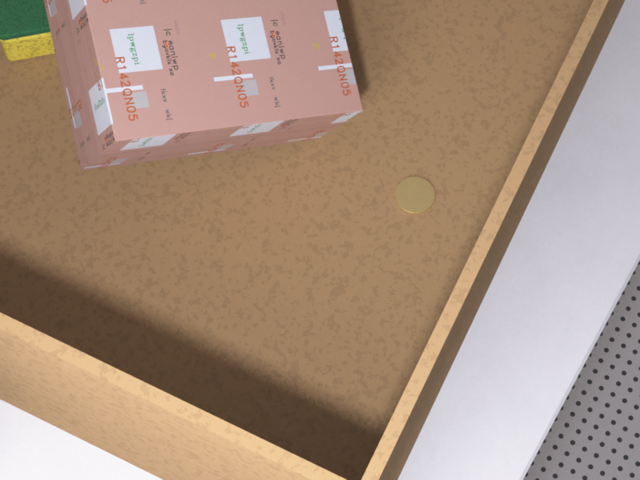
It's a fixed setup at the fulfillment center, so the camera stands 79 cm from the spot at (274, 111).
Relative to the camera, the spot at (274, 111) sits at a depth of 79 cm.
